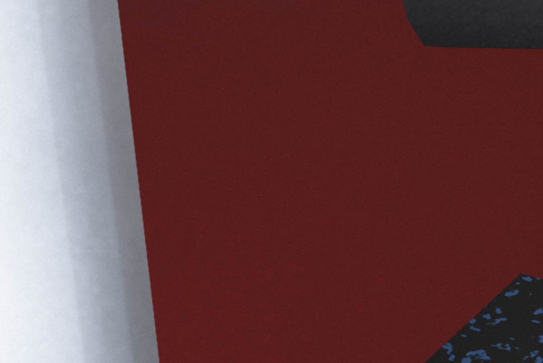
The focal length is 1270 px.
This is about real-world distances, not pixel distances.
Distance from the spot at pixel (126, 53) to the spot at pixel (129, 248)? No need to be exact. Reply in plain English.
Straight line: 301 centimeters.
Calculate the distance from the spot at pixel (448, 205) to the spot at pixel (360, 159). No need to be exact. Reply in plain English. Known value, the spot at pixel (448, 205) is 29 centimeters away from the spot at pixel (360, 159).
It comes to 29 centimeters.
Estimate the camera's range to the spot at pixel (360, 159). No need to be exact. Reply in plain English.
Depth: 264 centimeters.
